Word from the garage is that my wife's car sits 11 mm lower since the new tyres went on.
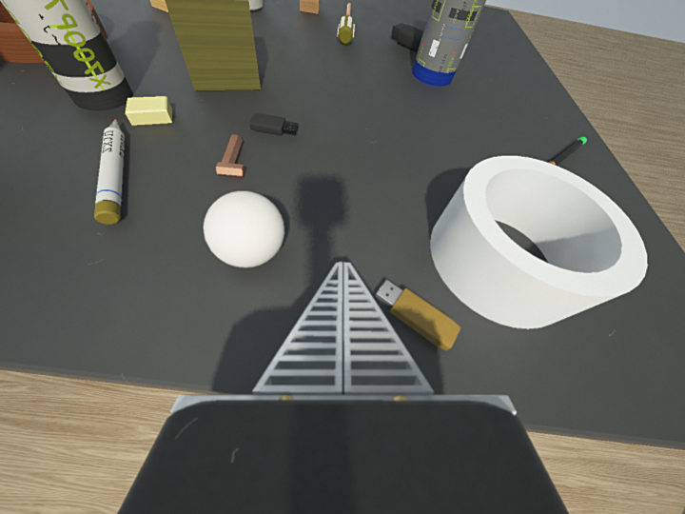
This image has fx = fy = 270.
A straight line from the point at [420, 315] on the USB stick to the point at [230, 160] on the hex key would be 174 mm long.
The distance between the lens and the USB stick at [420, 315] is 151 mm.
